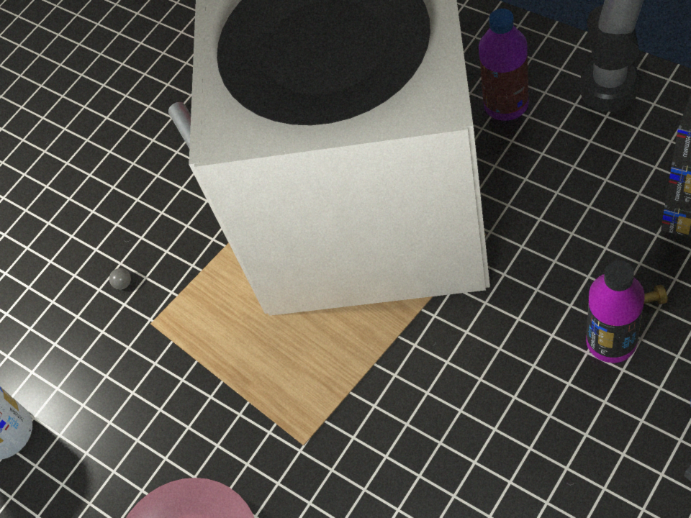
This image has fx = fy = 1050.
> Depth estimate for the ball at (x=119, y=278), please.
137.7 centimetres
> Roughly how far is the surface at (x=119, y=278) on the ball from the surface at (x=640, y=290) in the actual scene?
65.9 centimetres
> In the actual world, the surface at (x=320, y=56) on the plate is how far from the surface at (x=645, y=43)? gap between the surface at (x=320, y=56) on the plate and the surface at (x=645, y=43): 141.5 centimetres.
141.5 centimetres
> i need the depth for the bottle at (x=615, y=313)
114.8 centimetres
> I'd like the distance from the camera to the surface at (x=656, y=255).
131.1 centimetres
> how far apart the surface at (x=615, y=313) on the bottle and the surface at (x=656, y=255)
19.9 centimetres
